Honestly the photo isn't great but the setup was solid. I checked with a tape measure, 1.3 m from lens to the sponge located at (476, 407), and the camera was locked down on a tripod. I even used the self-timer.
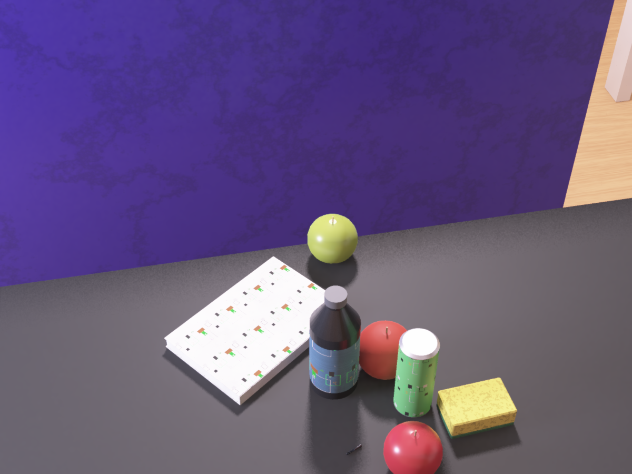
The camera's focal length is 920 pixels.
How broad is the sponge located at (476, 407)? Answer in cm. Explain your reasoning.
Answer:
Depth = 130.0 cm (as stated)
Edges: (471, 384), (482, 431)
Size in pixels = √((482 − 471)² + (431 − 384)²) = 48 px
Real size = depth × size in pixels ÷ focal length = 130.0 × 48 ÷ 920 = 6.8 cm
